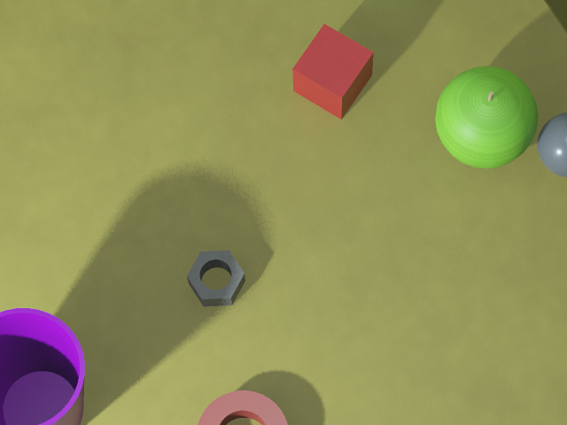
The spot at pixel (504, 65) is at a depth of 139 centimeters.
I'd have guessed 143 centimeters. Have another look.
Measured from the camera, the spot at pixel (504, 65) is 139 centimeters away.
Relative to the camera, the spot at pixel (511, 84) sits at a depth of 132 centimeters.
